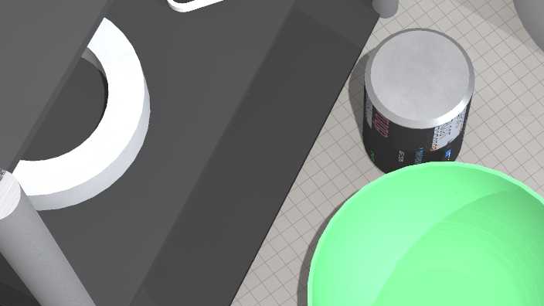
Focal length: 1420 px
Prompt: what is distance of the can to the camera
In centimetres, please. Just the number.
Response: 94

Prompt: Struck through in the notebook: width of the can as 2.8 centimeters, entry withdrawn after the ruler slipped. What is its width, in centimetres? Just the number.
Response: 7.1

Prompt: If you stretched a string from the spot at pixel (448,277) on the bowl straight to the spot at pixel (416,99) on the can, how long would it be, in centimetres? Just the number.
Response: 14.3

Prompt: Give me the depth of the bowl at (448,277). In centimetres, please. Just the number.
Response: 100.8

